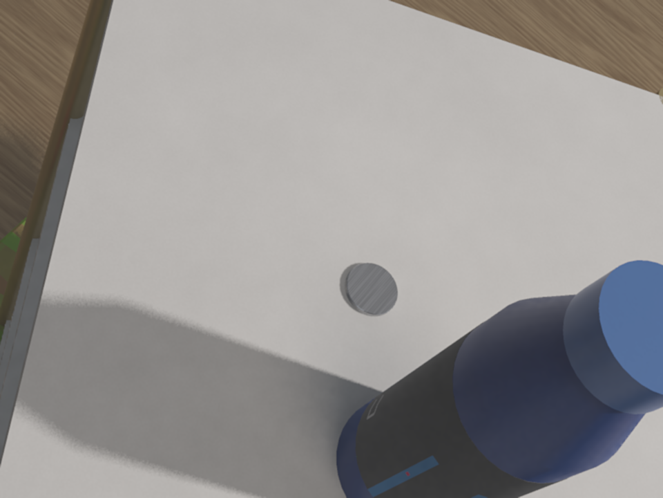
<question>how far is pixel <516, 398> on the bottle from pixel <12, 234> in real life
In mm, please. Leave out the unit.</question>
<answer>582</answer>
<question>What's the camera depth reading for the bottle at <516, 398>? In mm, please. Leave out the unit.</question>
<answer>229</answer>
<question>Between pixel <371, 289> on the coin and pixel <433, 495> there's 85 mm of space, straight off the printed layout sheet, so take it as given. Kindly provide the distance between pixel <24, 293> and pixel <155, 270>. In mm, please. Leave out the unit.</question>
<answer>286</answer>
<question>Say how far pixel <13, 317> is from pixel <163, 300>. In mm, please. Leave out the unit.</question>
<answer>285</answer>
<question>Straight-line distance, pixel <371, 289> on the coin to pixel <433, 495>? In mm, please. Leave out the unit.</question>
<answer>85</answer>
